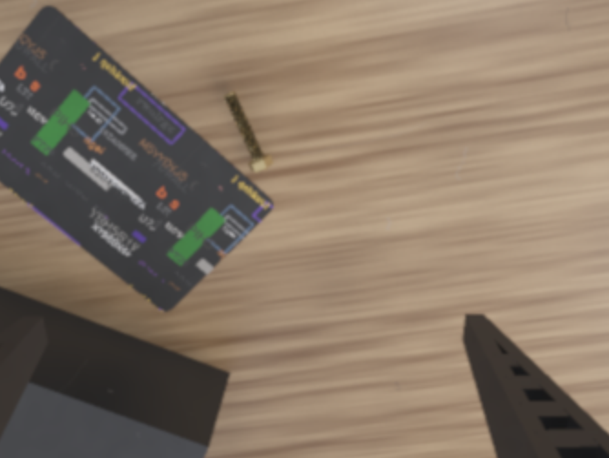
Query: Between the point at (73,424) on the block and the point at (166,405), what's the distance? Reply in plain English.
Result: The 3D distance between the point at (73,424) on the block and the point at (166,405) comes to 2.6 centimetres.
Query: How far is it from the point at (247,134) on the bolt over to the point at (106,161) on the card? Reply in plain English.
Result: Straight-line distance, the point at (247,134) on the bolt to the point at (106,161) on the card: 4.4 centimetres.
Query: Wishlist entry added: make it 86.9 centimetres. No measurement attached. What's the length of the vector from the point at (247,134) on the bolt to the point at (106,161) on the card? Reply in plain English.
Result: The 3D distance between the point at (247,134) on the bolt and the point at (106,161) on the card comes to 4.4 centimetres.
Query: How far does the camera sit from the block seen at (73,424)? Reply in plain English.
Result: The block seen at (73,424) has a depth from the camera of 17.9 centimetres.
